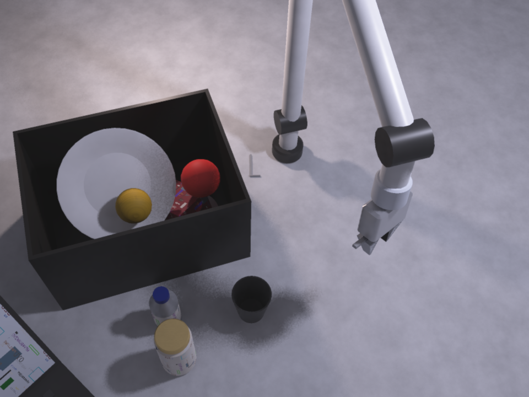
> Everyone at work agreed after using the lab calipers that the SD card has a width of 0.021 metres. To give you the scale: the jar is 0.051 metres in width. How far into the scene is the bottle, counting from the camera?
About 0.833 metres
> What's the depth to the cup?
About 0.928 metres
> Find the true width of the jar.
0.051 metres
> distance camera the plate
About 0.887 metres
